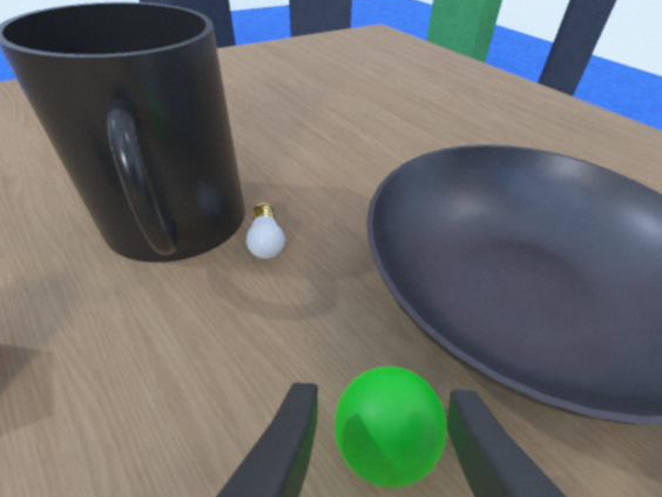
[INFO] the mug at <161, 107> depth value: 18.1 centimetres
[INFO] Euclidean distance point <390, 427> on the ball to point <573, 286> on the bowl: 16.4 centimetres
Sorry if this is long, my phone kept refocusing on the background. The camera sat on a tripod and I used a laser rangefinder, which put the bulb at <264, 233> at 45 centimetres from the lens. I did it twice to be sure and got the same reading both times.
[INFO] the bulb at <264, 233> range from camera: 45 centimetres
